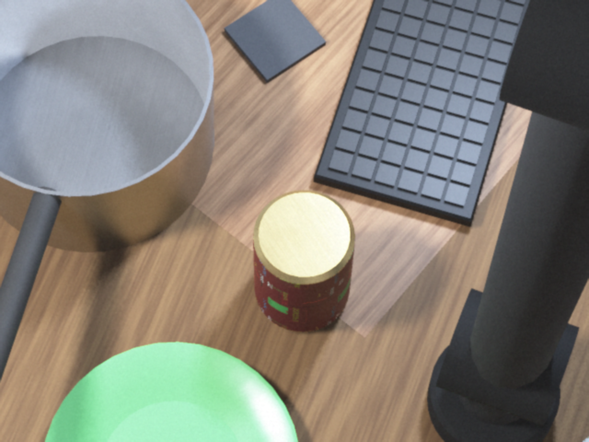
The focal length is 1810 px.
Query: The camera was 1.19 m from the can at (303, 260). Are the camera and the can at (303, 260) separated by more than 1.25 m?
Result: nope
